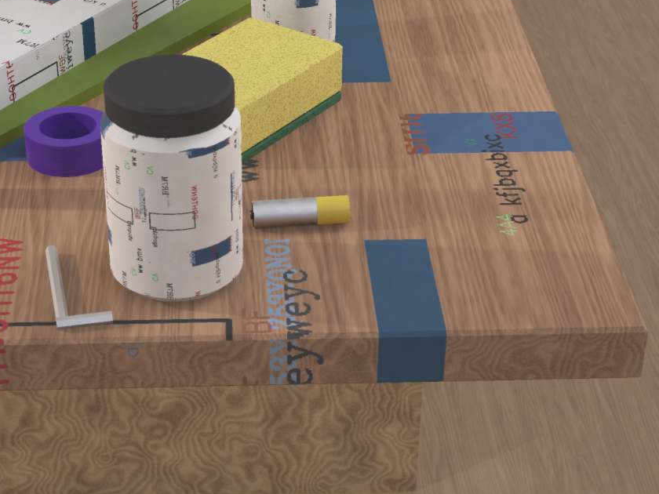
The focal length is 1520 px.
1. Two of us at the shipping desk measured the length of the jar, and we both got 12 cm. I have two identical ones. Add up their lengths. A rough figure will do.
24 cm
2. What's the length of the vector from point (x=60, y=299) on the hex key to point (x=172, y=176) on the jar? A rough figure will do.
~9 cm
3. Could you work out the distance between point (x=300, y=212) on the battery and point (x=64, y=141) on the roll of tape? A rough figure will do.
~15 cm
